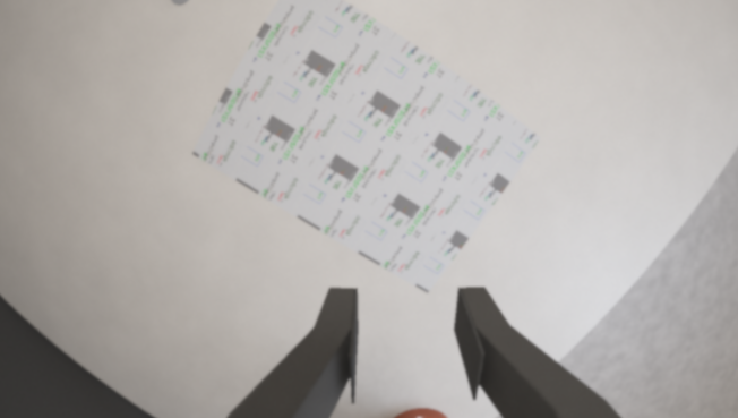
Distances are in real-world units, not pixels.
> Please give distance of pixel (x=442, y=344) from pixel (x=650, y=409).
185.8 cm
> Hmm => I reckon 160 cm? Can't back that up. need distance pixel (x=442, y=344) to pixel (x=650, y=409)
185.8 cm
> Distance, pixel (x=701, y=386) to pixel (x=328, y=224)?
225.2 cm
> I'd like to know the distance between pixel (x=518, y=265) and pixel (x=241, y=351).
34.8 cm
